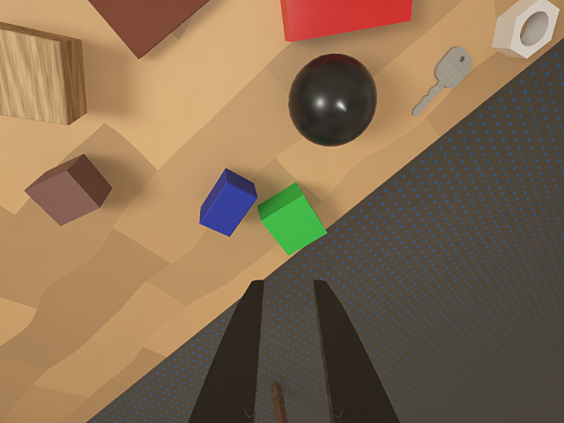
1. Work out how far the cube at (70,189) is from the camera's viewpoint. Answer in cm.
Around 19.5 cm.
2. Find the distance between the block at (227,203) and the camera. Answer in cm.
Around 22.5 cm.
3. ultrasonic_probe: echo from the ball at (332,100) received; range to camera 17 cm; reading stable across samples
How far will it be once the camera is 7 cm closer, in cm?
10 cm.
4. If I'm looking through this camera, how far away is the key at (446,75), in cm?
Around 22.7 cm.
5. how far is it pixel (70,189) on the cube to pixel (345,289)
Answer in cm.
Around 127.7 cm.
